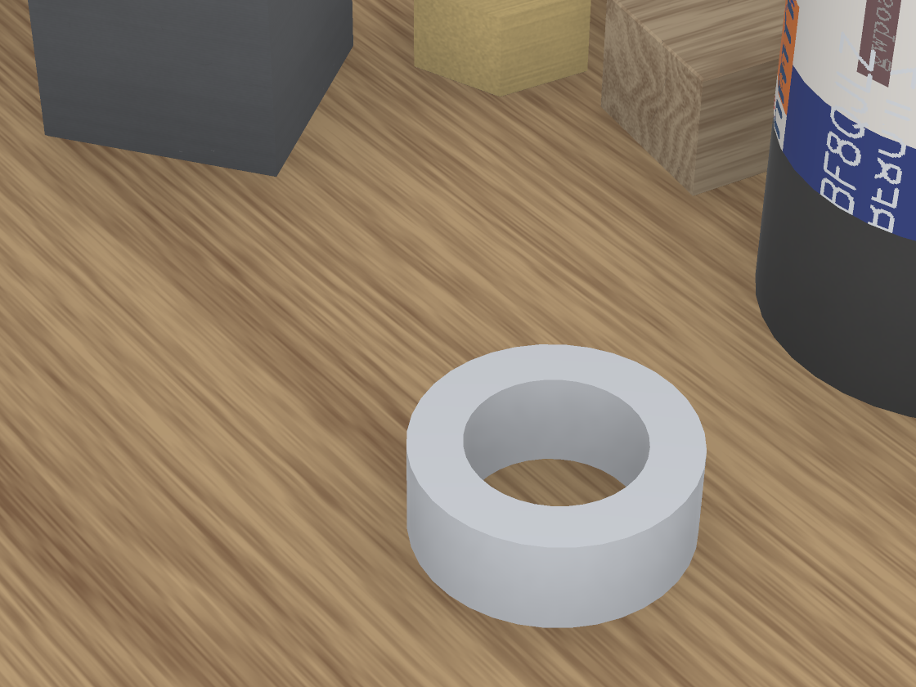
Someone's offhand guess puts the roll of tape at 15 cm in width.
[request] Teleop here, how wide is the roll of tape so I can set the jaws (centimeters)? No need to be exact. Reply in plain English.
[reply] That'd be about 5 cm.
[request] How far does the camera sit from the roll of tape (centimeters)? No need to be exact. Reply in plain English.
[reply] Depth: 39 cm.
